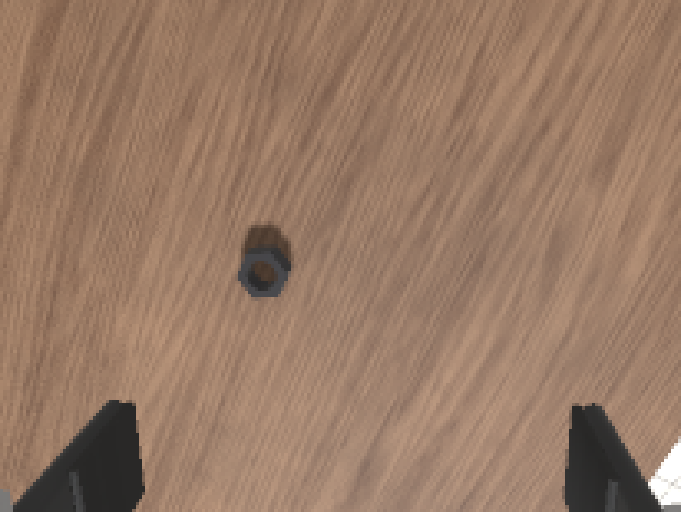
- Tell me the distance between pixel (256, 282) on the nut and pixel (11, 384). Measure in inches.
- 5in
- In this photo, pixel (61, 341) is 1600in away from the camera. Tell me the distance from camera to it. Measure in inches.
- That 1600in doesn't fit this picture. I'd estimate 12in.
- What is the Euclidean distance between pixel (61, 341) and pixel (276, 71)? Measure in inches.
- 6in
